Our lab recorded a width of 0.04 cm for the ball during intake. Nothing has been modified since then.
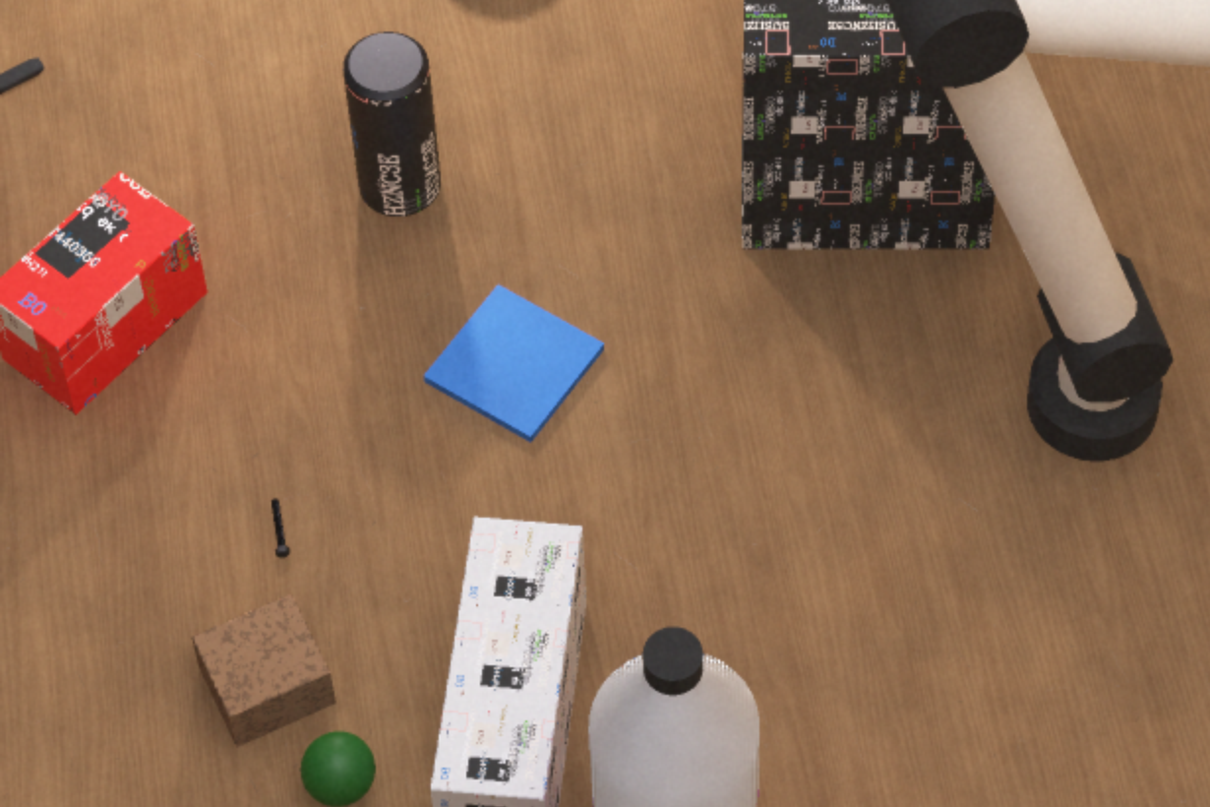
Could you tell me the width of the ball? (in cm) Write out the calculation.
0.04 cm can't be right, so I'll go by the picture.
Depth ≈ 208.5 cm
Endpoints: (302, 769), (374, 769)
Size in the image = 374 - 302 = 72 px
Focal length ≈ 3670 px
True size = depth × size in the image / focal length = 208.5 × 72 / 3670 = 4.1 cm
